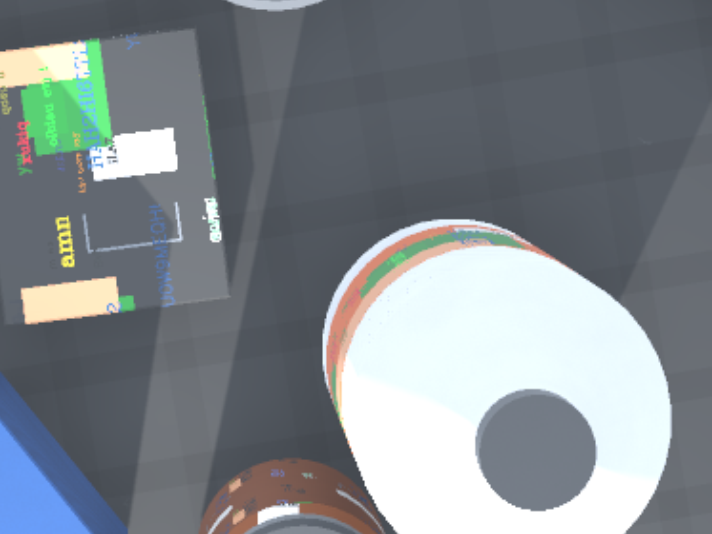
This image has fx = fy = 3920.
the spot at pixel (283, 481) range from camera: 1.246m
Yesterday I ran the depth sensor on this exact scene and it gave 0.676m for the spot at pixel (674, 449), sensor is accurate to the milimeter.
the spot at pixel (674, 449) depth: 0.676m
